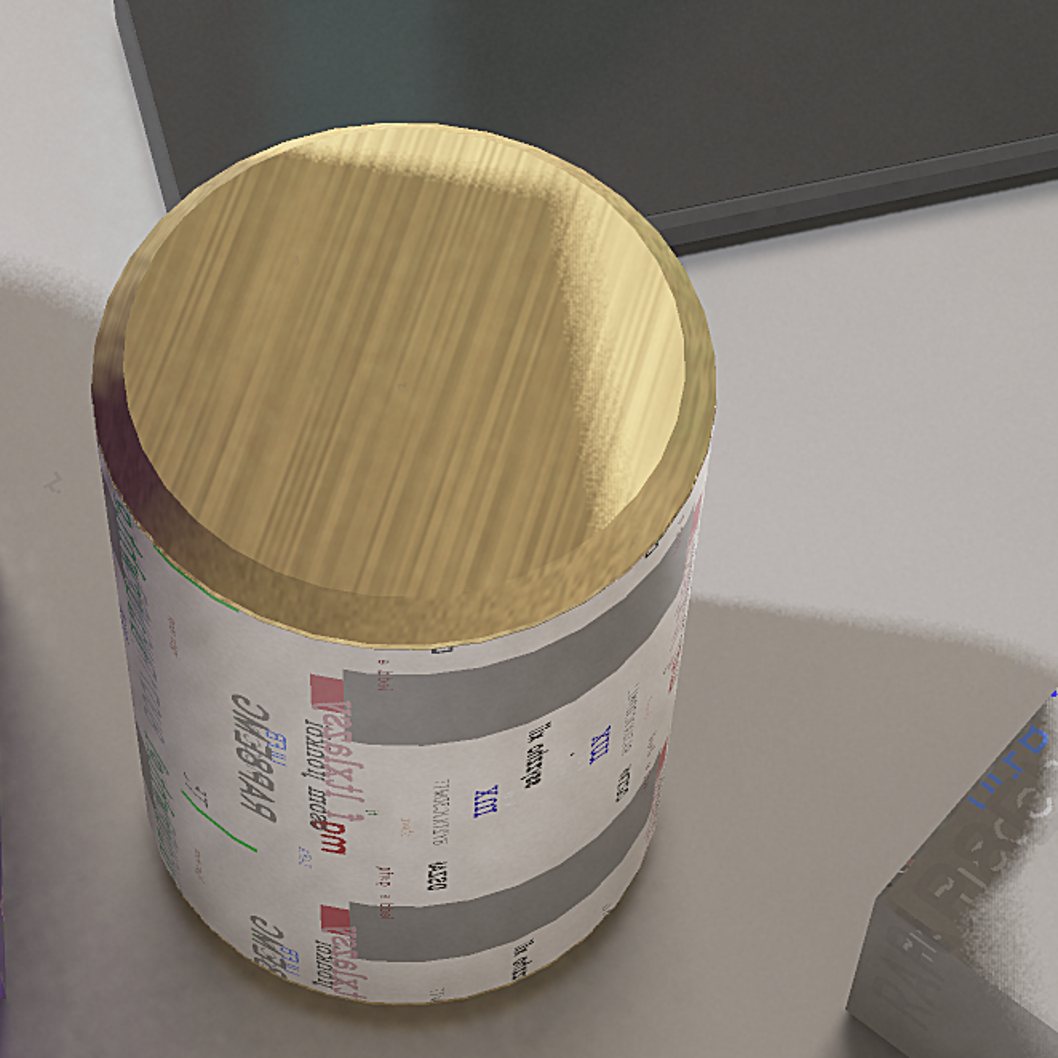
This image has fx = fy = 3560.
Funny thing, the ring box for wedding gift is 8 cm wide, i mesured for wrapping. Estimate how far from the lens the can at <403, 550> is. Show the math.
Real size ≈ 7.2 cm
Endpoints: (118, 602), (698, 523)
Apparent size = √((698 − 118)² + (602 − 523)²) = 585 px
Distance from the camera = focal length × real size ÷ apparent size = 3560 × 7.2 ÷ 585 = 43.8 cm
